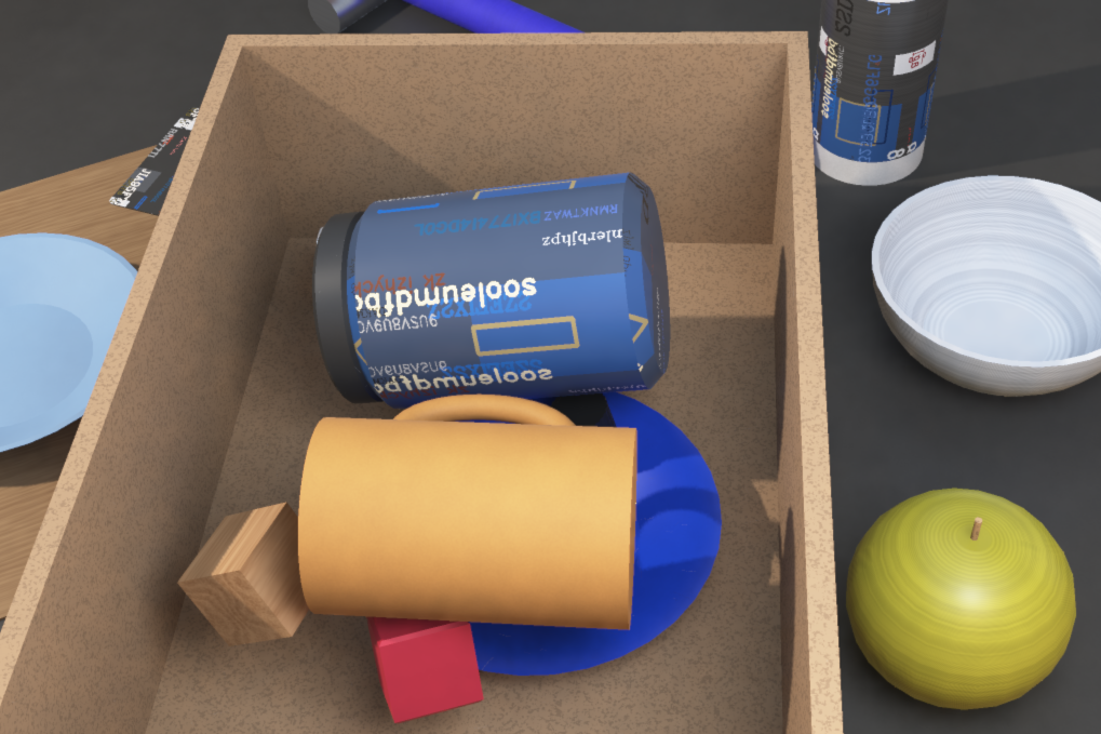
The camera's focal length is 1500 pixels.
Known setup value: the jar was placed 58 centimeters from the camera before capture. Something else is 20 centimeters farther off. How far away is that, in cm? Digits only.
78
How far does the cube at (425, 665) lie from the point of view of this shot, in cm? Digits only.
53.1
